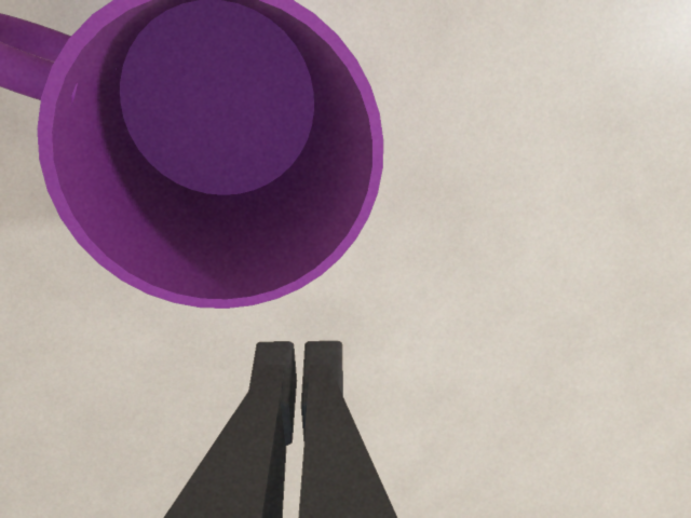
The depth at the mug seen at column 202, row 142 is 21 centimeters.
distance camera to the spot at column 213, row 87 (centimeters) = 20
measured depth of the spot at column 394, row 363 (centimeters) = 29
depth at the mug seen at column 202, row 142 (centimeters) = 21
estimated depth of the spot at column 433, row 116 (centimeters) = 23
